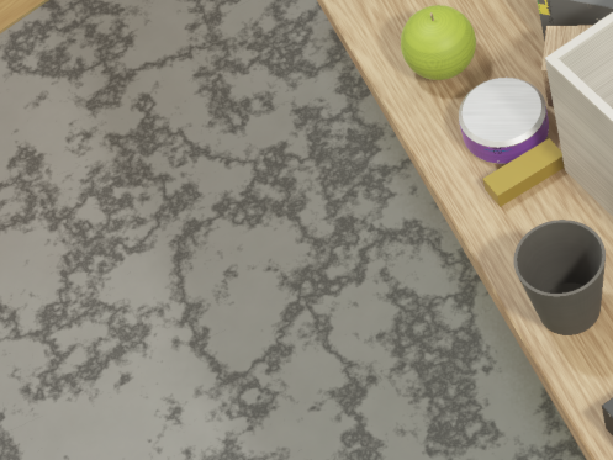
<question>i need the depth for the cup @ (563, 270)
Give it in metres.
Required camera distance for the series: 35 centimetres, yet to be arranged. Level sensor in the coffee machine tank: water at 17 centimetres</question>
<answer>1.96 m</answer>
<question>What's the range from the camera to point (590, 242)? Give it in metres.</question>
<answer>1.91 m</answer>
